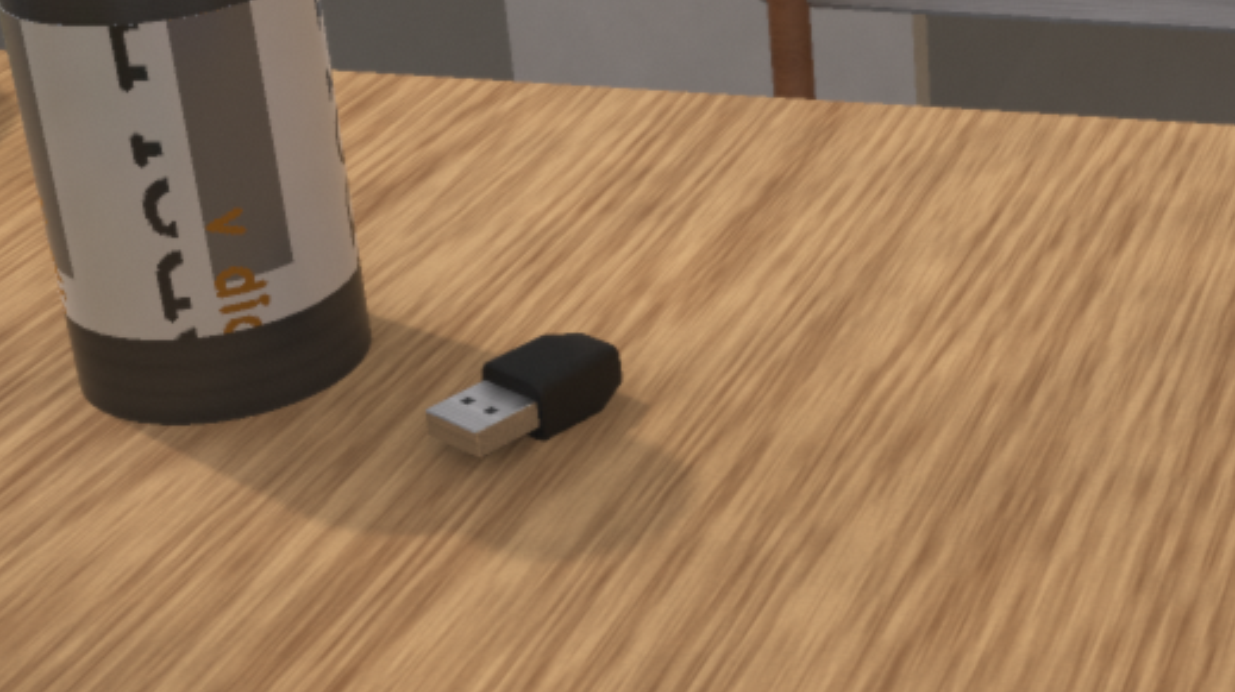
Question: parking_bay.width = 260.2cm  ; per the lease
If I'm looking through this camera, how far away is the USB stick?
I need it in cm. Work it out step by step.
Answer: True size: about 1.4 cm
Edge pixels: (505, 355), (546, 438)
Size in the image = sqrt((546 - 505)^2 + (438 - 355)^2) = 93 px
Focal length: about 2360 px
Depth = focal length * true size / size in the image = 2360 * 1.4 / 93 = 35.5 cm
